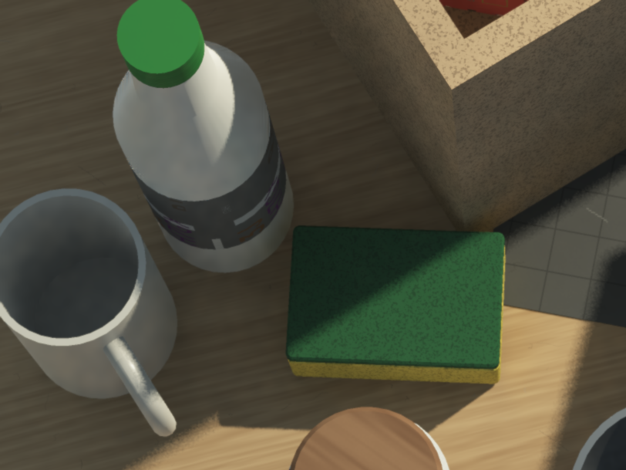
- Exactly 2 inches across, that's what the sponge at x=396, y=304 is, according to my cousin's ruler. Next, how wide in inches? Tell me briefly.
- 2 inches, going by the figure you gave.
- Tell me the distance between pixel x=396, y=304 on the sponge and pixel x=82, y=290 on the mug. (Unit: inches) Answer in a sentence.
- It comes to 4.5 inches.
